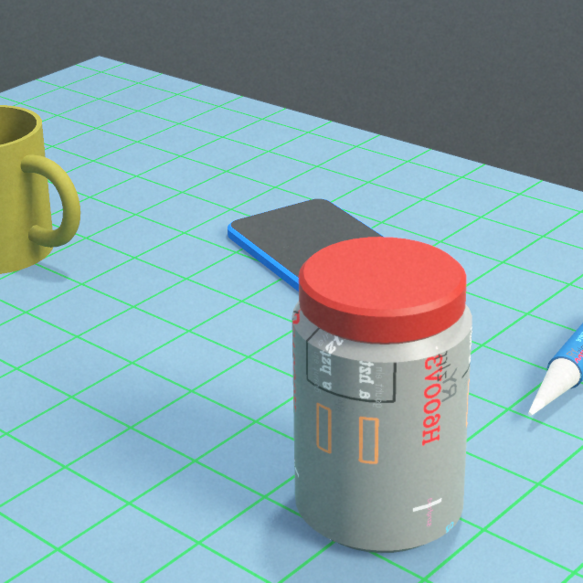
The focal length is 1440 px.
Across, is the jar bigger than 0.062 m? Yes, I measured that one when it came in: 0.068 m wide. Yep
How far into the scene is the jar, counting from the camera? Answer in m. 0.544
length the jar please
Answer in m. 0.126
